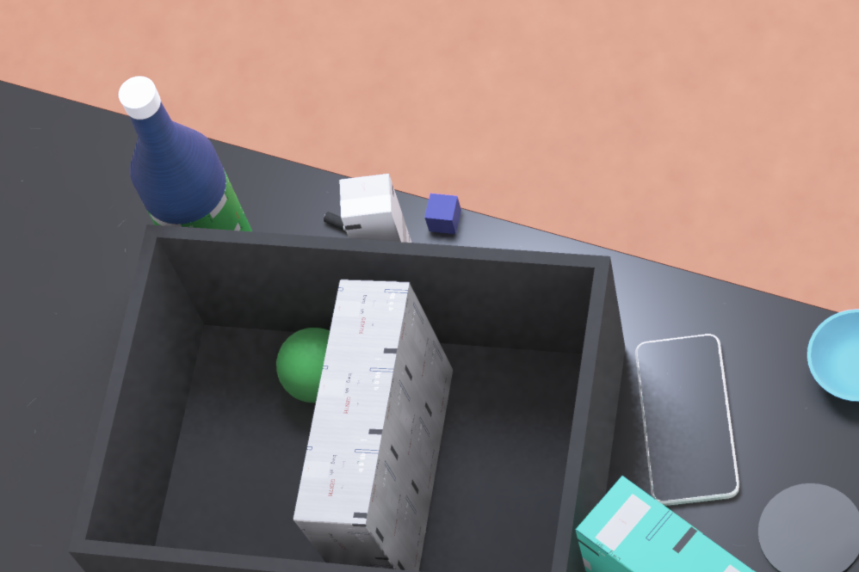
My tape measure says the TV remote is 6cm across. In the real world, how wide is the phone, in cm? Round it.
I'd put it at 7cm.
